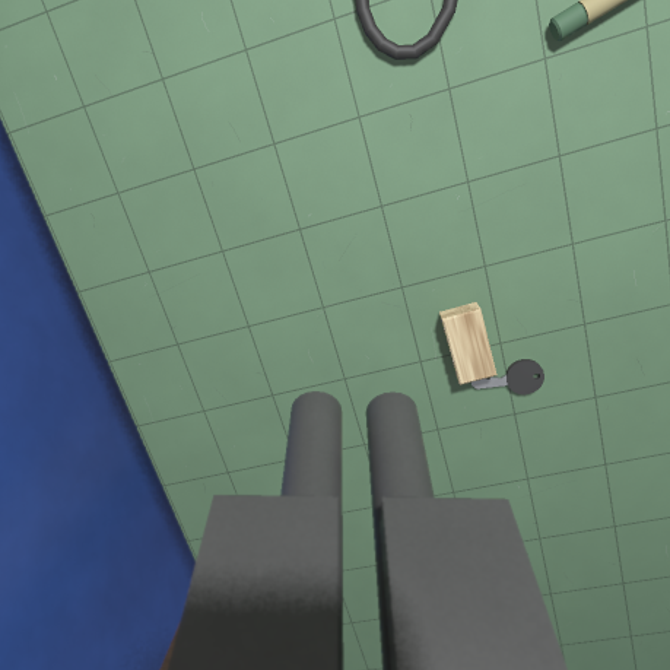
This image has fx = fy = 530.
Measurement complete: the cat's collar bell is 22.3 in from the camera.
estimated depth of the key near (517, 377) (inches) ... 12.6
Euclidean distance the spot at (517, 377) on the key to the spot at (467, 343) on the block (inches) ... 1.7
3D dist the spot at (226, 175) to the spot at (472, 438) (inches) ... 8.6
